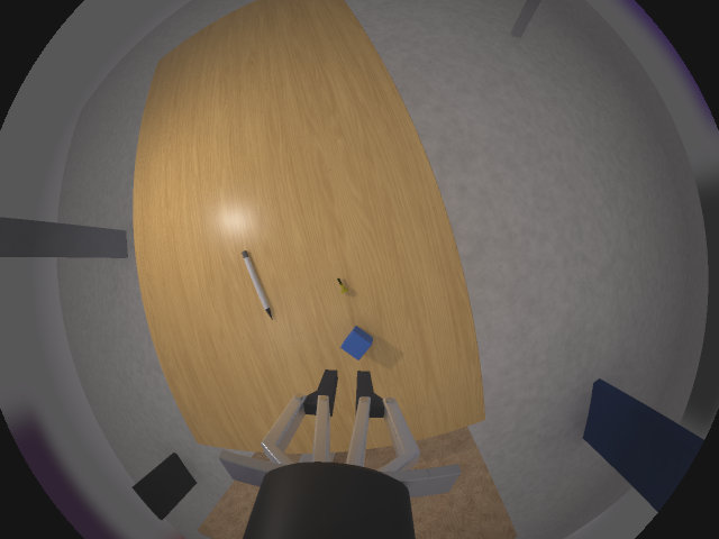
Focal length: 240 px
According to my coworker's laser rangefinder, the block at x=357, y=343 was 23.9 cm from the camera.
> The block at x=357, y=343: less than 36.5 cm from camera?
Yes
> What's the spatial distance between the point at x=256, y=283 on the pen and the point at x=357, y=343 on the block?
~13.7 cm
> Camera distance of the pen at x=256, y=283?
~26.7 cm
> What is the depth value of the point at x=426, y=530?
~18.2 cm
